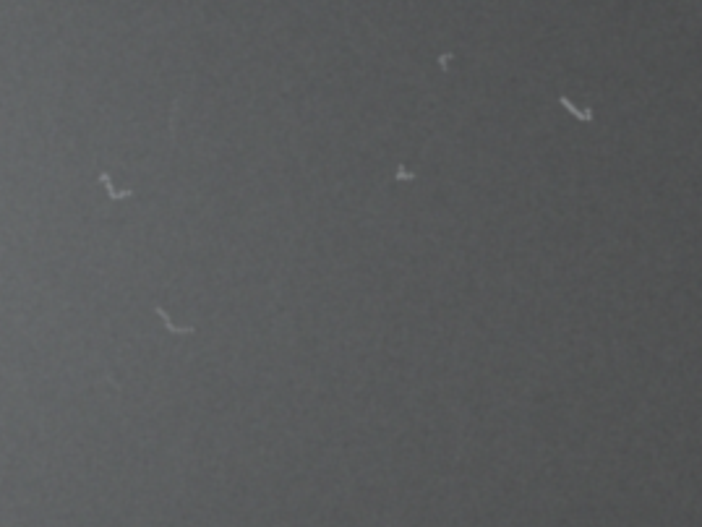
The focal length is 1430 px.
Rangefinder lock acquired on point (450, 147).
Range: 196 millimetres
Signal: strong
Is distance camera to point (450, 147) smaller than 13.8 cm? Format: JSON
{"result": false}
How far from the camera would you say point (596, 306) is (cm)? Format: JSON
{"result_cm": 18.9}
